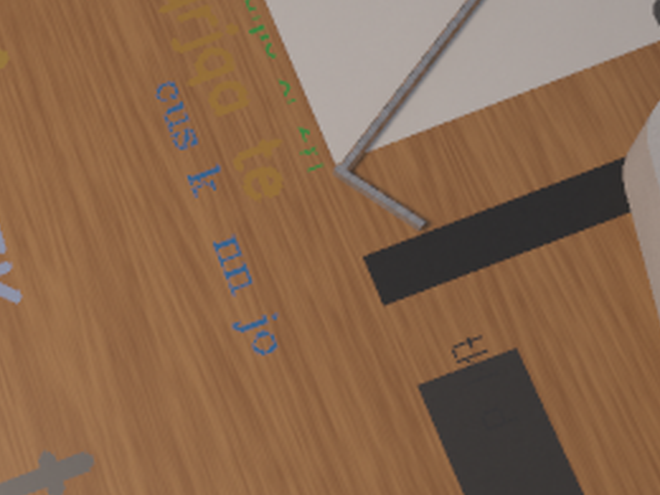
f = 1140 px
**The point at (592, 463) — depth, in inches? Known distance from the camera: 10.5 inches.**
10.5 inches

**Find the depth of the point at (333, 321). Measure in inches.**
11 inches

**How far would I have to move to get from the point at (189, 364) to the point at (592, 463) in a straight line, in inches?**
3.8 inches

